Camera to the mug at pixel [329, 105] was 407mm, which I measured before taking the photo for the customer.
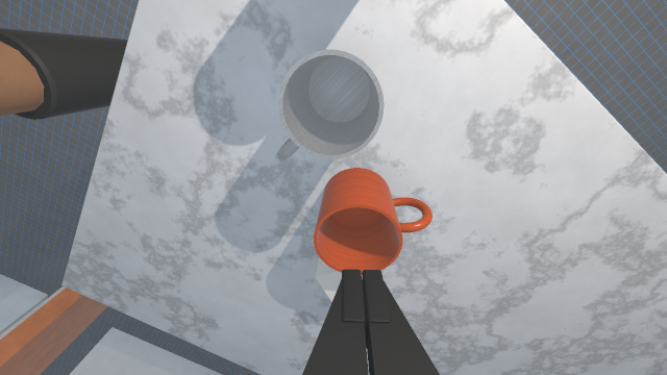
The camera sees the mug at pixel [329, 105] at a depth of 407mm.
